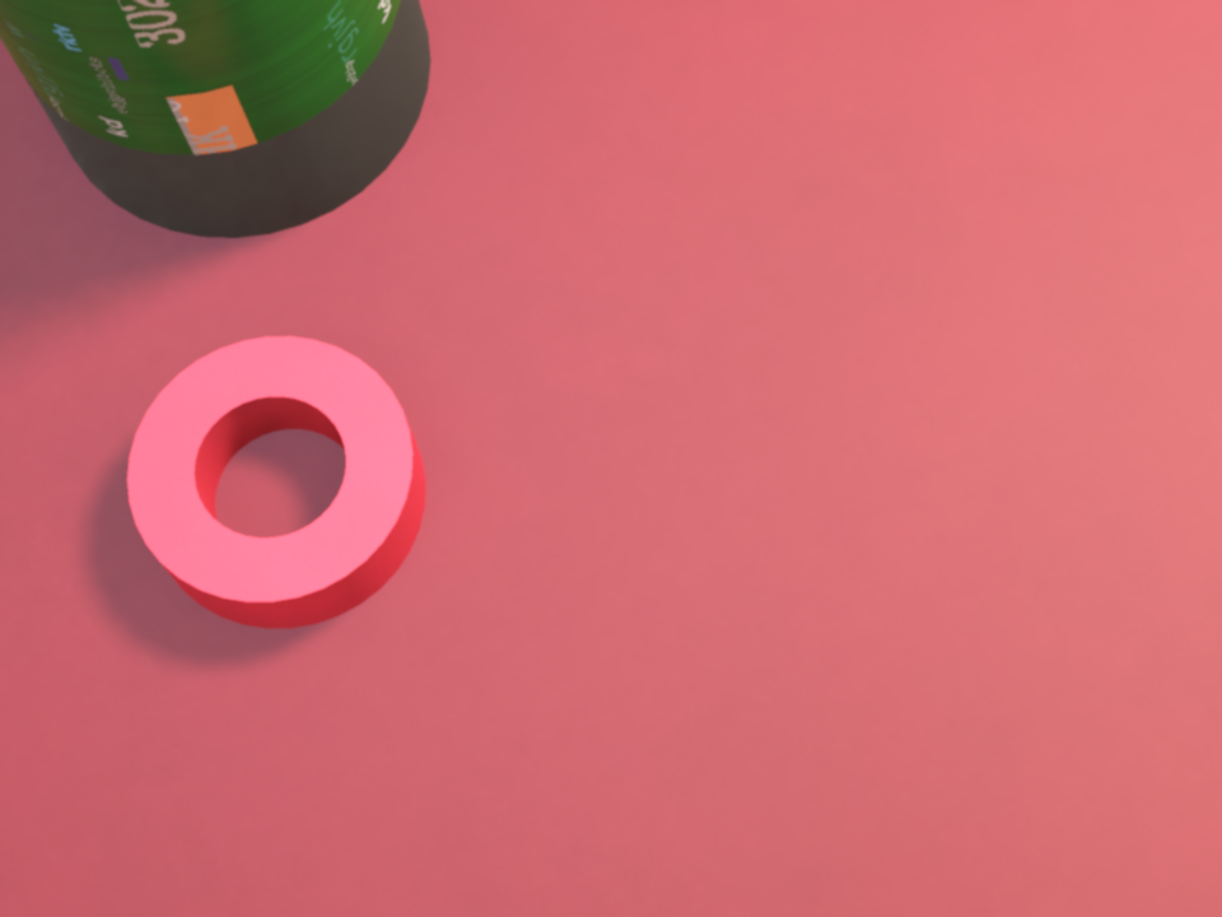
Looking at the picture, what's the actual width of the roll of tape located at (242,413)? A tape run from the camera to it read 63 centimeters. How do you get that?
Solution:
Depth: about 63.0 cm (your figure)
Edge pixels: (167, 569), (392, 393)
Size in pixels = sqrt((392 - 167)^2 + (569 - 393)^2) = 286 px
Focal length: about 2400 px
Physical size = depth * size in pixels / focal length = 63.0 * 286 / 2400 = 7.5 cm
